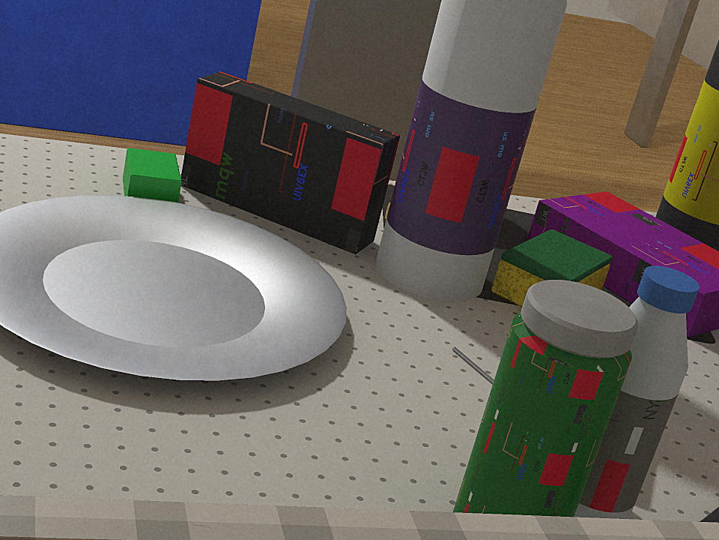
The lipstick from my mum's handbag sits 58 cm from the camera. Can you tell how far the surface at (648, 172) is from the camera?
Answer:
about 378.3 cm
